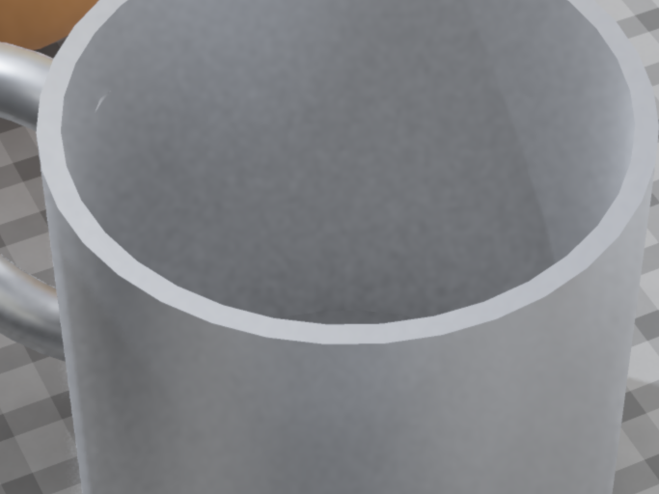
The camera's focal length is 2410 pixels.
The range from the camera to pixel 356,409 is 11.2 inches.
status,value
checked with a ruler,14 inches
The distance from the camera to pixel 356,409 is 14 inches.
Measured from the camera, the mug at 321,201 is 18 inches away.
